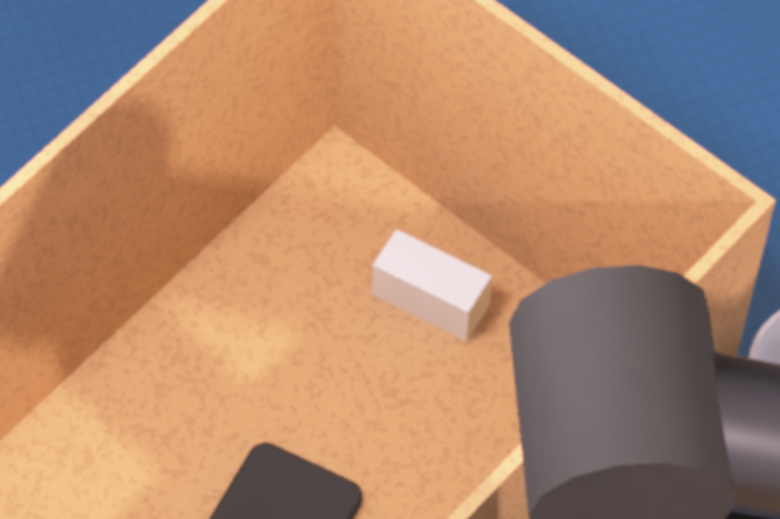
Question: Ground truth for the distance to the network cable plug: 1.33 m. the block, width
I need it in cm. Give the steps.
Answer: Depth: about 173.8 cm
Opposite edges: (416, 314), (445, 254)
Span in the image = sqrt((445 - 416)^2 + (314 - 254)^2) = 67 px
Focal length: about 3020 px
Physical span = depth * span in the image / focal length = 173.8 * 67 / 3020 = 3.9 cm
